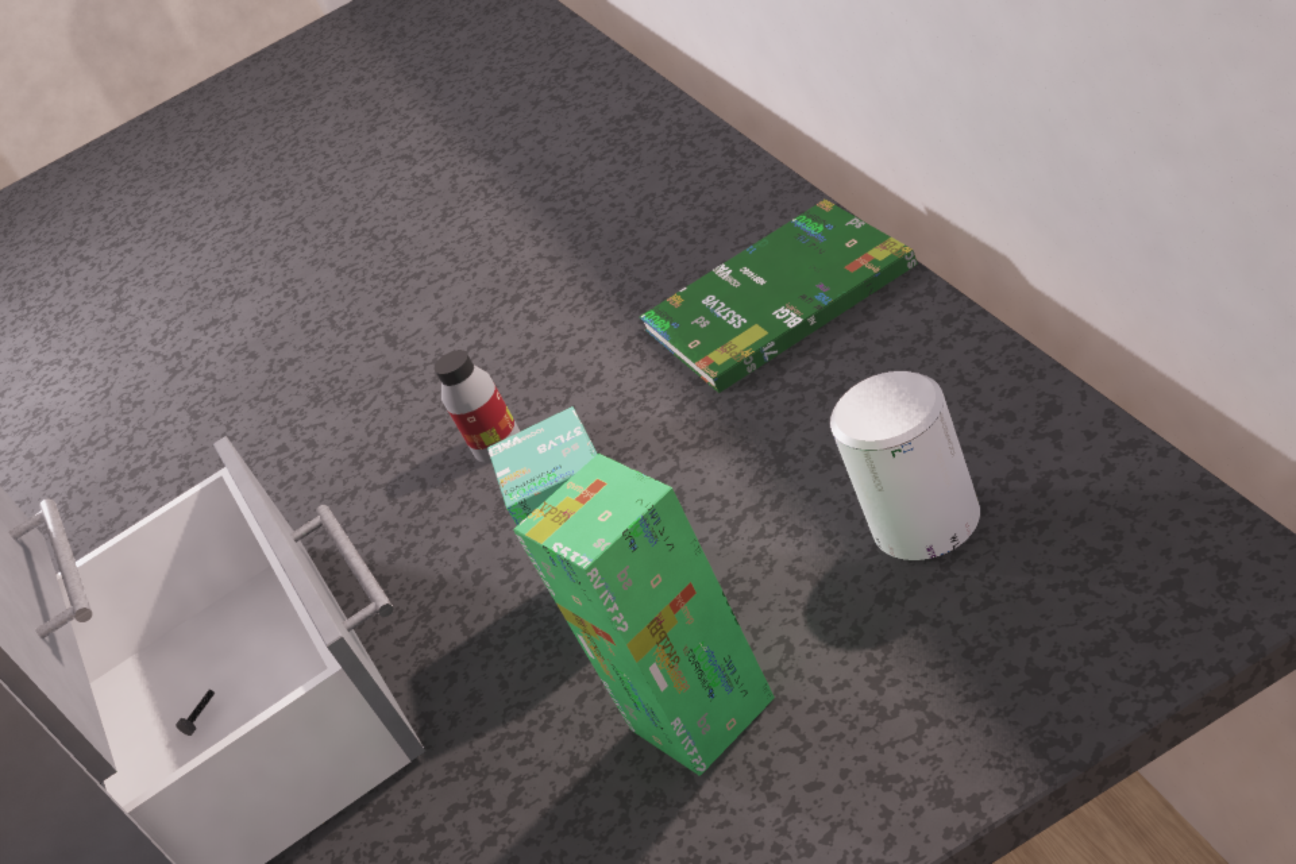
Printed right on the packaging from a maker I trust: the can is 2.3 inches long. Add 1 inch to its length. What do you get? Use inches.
3.3 inches.
